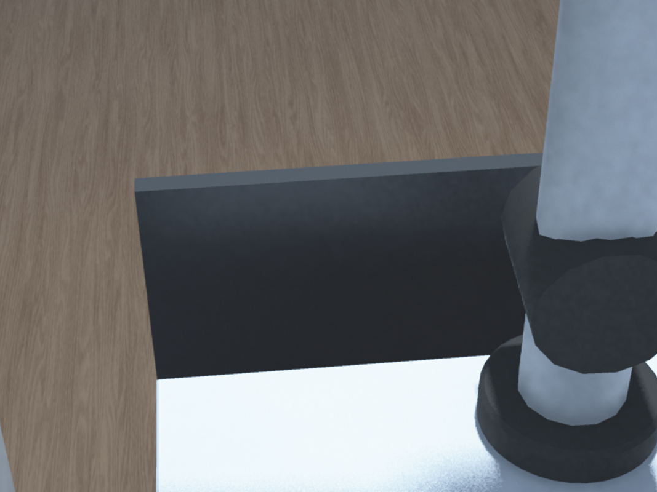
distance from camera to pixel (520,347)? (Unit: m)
1.05
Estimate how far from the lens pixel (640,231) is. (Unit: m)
0.875
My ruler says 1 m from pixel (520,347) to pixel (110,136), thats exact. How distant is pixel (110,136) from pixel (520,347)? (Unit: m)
1
